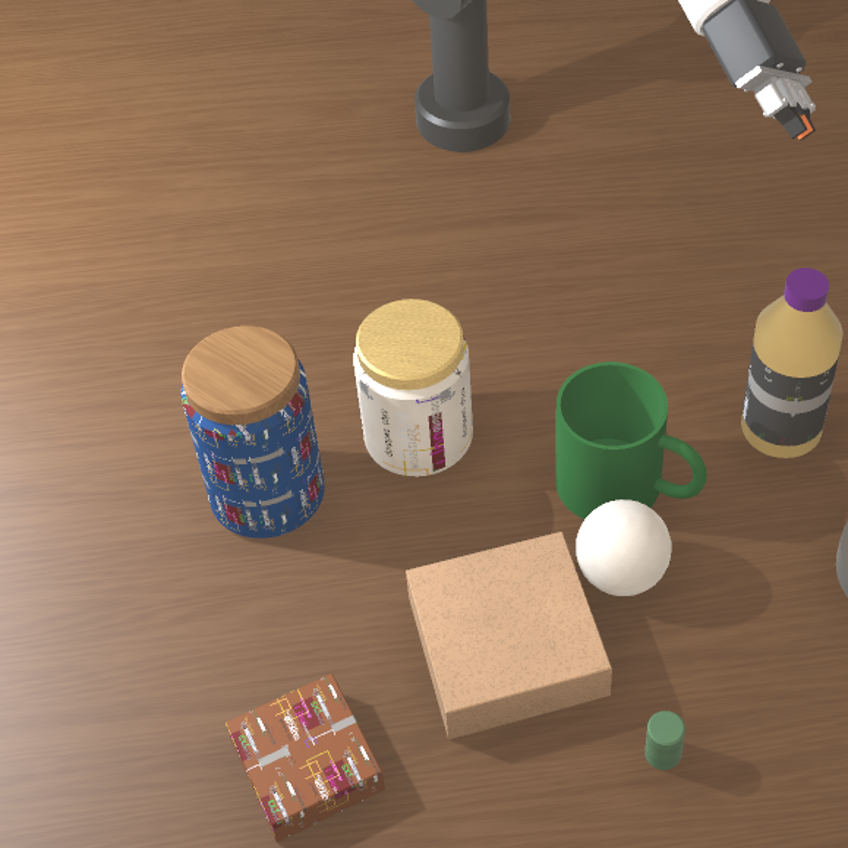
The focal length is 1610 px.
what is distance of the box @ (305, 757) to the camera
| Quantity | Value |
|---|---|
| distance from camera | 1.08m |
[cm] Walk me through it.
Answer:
Distance from the camera: about 108.0 cm (given)
So the depth is 108.0 cm.
